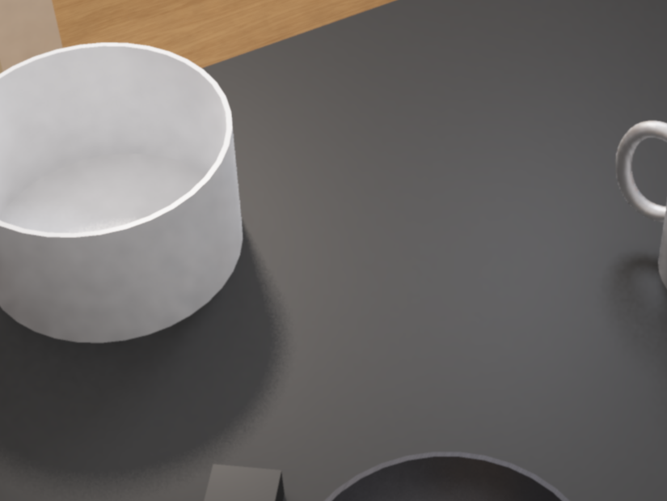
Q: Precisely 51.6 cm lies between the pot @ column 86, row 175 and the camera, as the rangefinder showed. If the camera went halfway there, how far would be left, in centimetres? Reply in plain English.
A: Going by the figure you gave, it's 25.8 cm.
